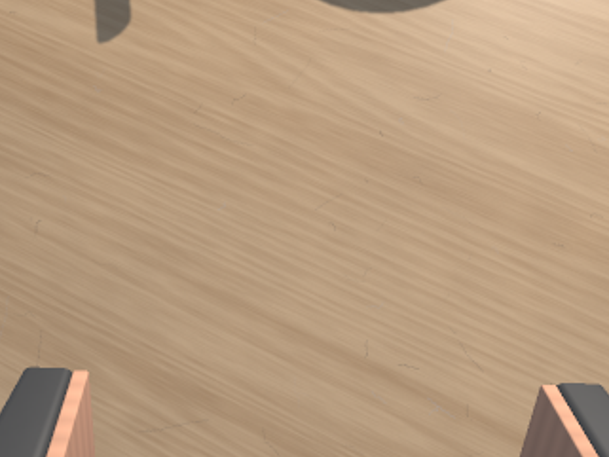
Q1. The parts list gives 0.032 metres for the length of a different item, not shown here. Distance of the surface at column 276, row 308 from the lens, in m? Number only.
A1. 0.24

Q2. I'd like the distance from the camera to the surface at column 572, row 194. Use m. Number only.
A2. 0.25

